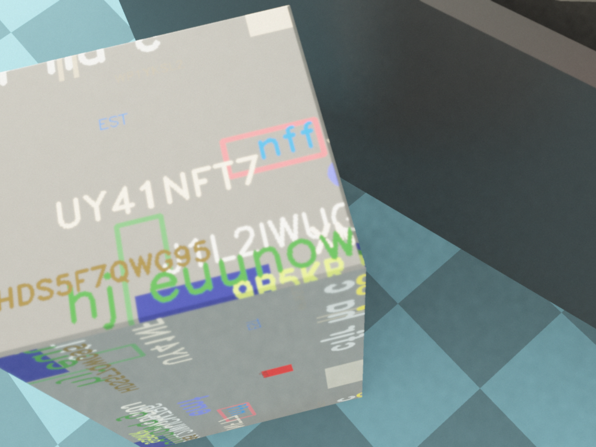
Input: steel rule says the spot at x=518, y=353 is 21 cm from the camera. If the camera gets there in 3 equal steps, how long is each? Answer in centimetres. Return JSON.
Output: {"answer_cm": 7}
